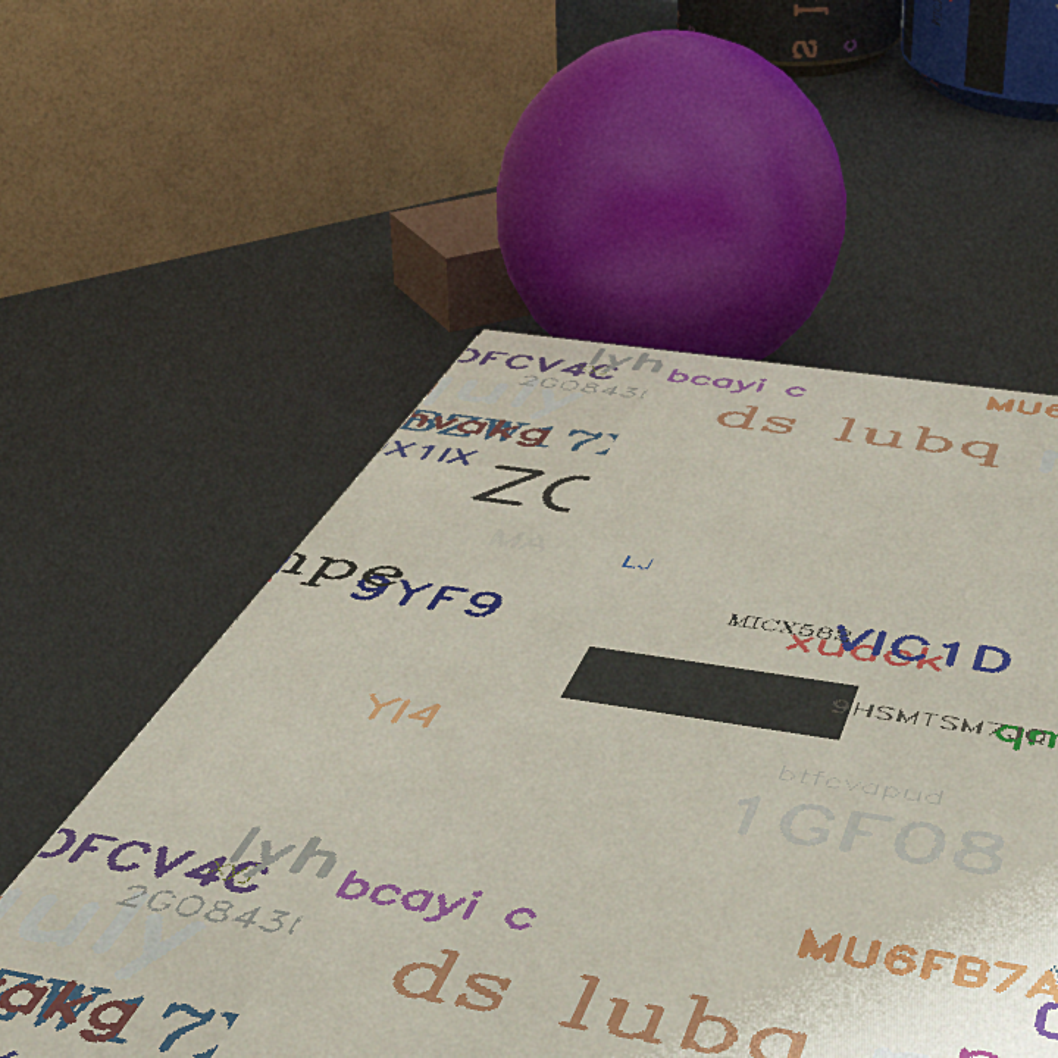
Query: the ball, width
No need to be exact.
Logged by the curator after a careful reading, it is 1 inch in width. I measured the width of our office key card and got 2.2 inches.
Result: 1 inch wide.
